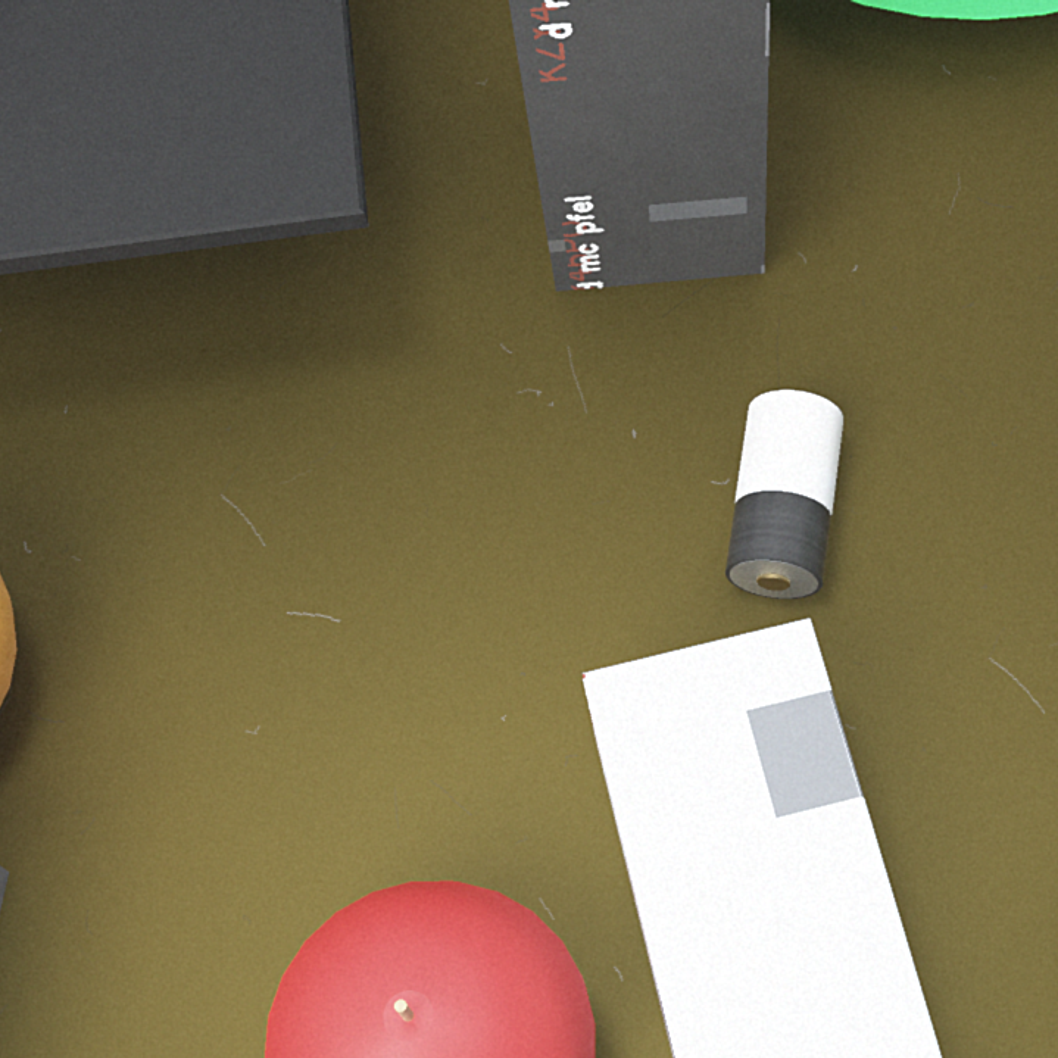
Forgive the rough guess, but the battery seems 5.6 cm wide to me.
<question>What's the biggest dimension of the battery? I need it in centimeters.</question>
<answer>5.5 cm</answer>
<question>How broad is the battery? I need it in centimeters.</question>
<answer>2.5 cm</answer>
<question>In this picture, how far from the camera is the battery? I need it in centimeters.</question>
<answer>50.1 cm</answer>
